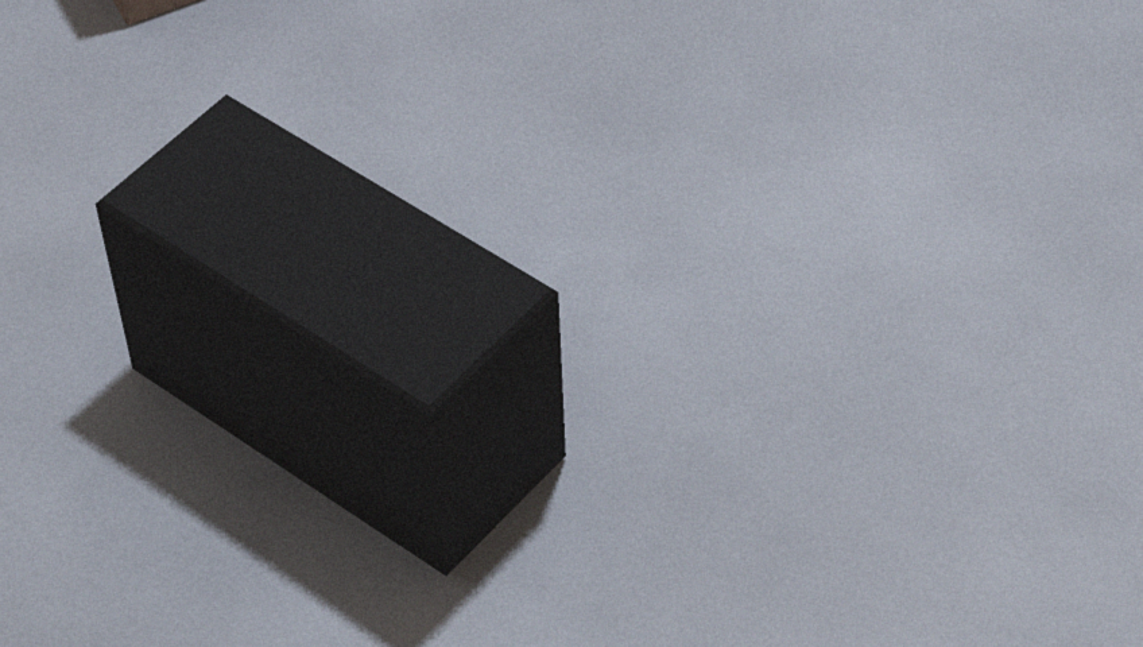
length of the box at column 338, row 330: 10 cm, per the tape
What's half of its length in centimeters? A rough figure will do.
5 cm
